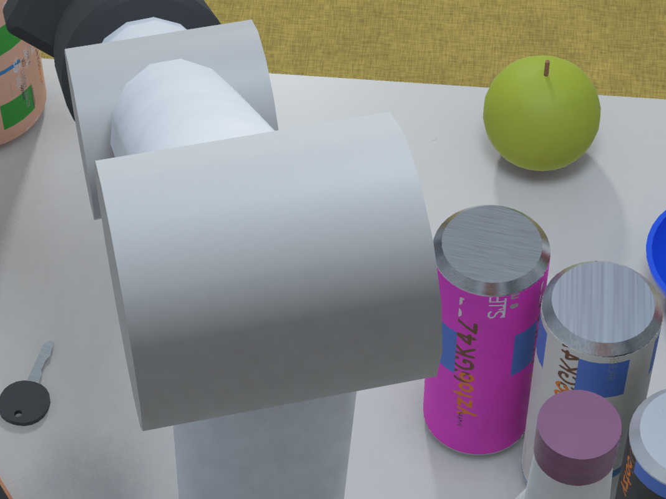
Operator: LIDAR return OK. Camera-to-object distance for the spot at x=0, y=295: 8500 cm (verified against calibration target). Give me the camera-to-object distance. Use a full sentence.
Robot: It looks closer to 102.9 cm, so I'd double-check that 8500 cm.
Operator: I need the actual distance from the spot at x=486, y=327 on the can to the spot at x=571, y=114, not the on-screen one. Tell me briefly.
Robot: My estimate is 20.3 cm.
